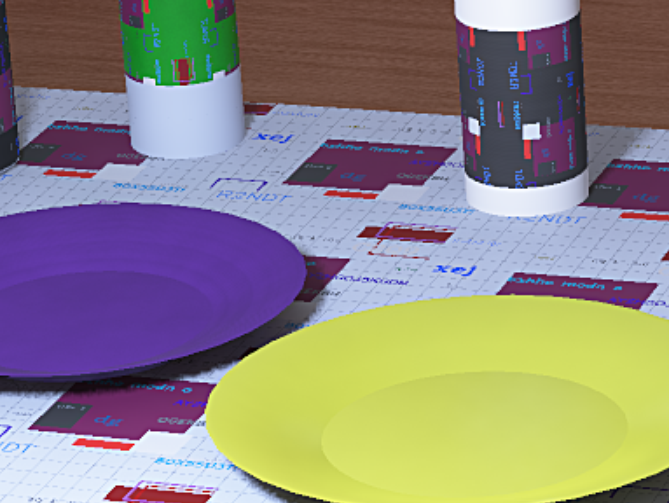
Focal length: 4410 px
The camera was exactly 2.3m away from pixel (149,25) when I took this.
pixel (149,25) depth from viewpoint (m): 2.3
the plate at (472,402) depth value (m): 2
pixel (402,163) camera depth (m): 2.3
